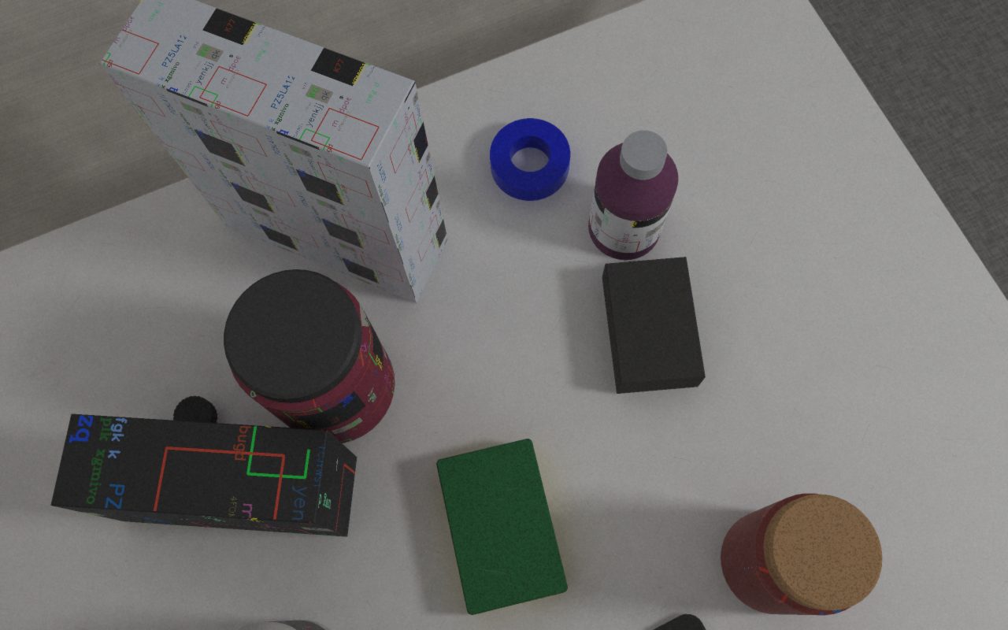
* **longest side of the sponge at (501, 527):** 0.106m
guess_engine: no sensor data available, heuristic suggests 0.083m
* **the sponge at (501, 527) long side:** 0.106m
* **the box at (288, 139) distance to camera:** 0.484m
